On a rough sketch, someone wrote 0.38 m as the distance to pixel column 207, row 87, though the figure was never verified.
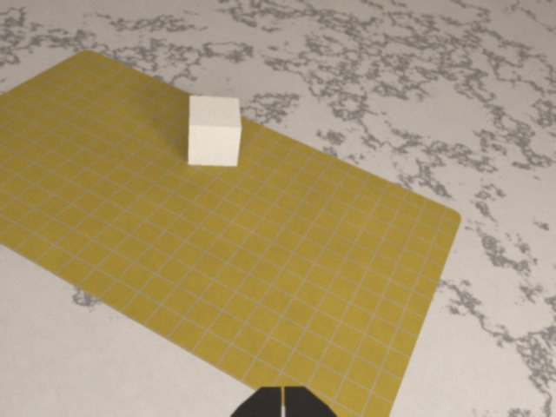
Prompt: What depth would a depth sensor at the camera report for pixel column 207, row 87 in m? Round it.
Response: Maybe 0.46 m.

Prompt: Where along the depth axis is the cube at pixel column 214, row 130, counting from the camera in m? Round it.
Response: Somewhere near 0.36 m.

